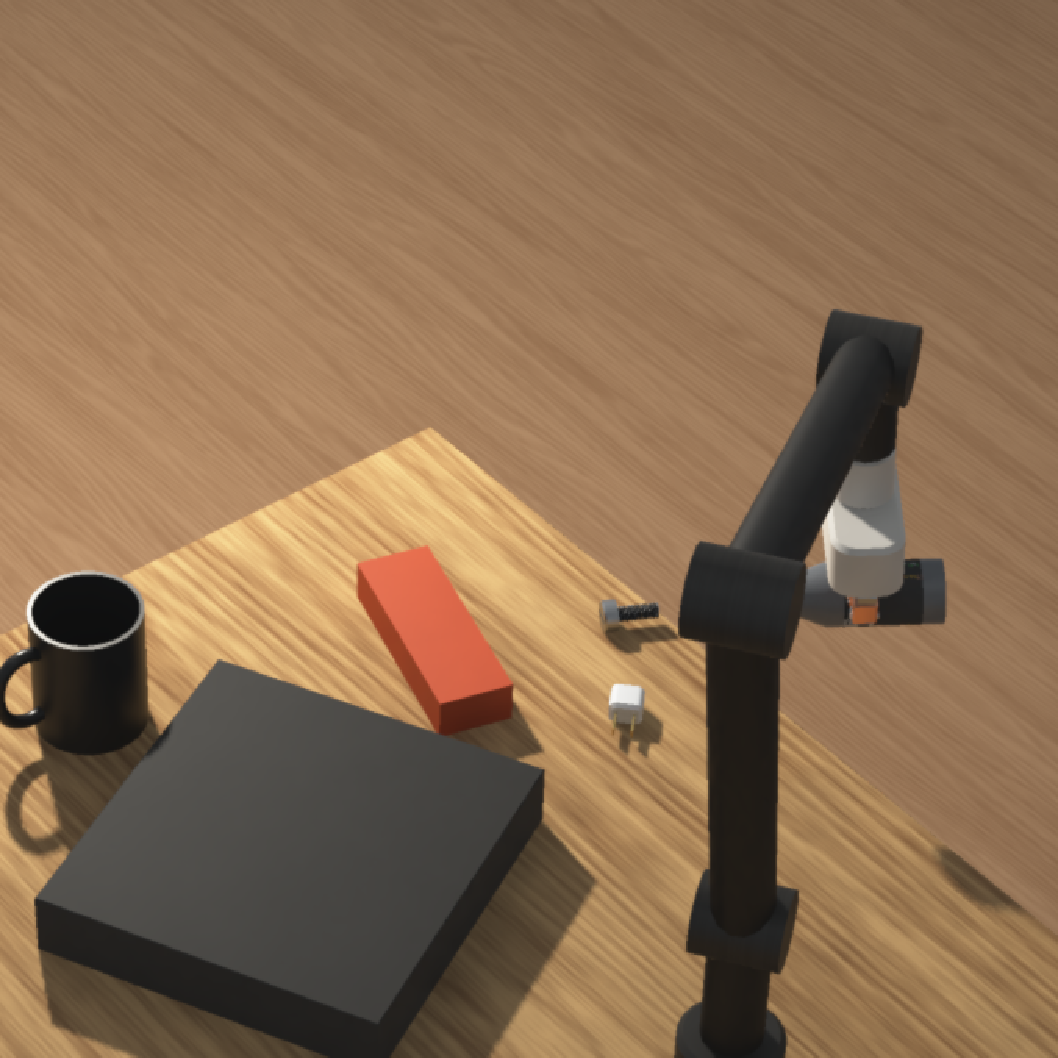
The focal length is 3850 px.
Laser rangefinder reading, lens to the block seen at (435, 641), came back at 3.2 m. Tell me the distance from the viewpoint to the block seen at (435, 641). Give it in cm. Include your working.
Distance ≈ 320.0 cm (from the question)
There's nothing to calculate: the depth is 320.0 cm.
